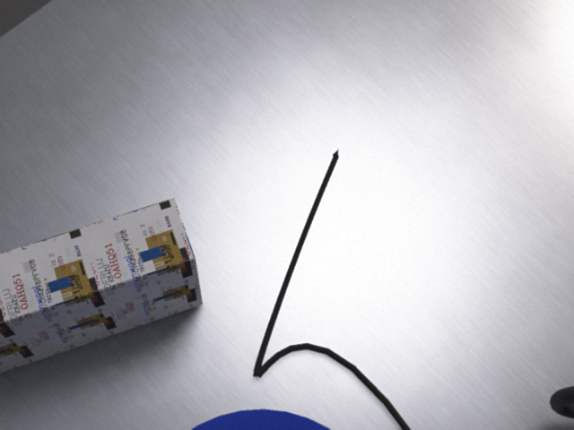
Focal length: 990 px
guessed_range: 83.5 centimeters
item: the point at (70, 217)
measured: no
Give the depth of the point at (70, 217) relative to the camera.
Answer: Approximately 67.3 centimeters.
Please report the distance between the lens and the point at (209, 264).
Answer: About 66.5 centimeters from the camera.
